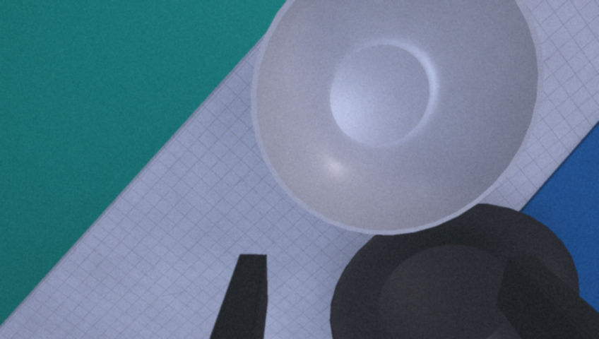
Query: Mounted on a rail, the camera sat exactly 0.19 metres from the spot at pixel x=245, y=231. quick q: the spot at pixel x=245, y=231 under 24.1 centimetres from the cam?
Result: Yes
